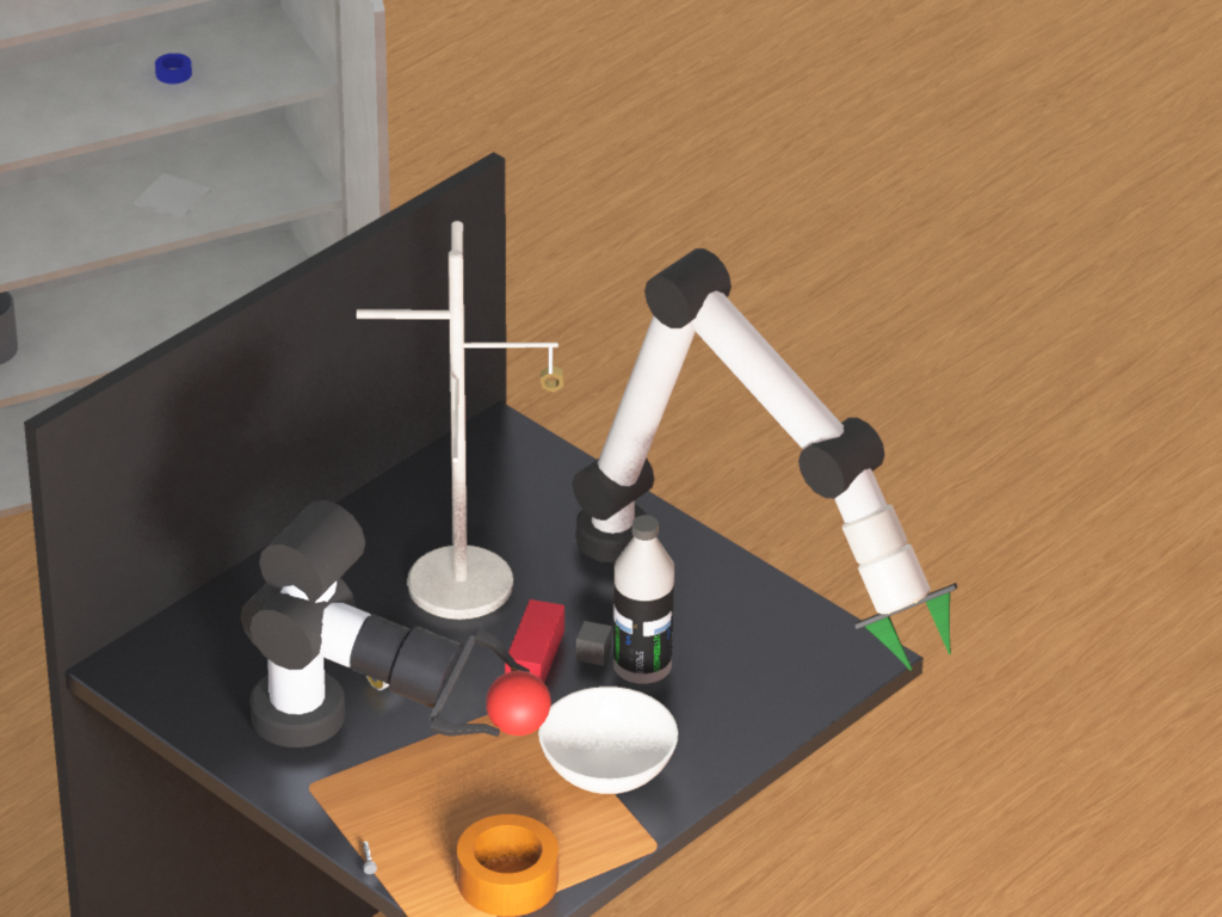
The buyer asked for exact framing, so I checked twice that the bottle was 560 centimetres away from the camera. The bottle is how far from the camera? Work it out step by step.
Distance from the camera = 560.0 cm (from the question)
So the depth is 560.0 cm.
